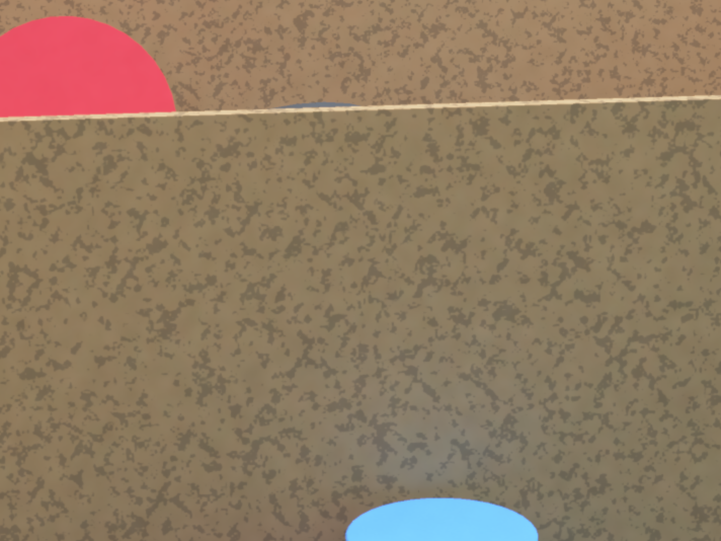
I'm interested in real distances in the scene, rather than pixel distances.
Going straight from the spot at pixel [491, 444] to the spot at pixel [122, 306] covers 107 millimeters.
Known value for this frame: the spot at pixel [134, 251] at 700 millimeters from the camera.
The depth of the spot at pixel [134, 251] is 700 millimeters.
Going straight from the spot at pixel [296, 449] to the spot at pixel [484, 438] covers 51 millimeters.
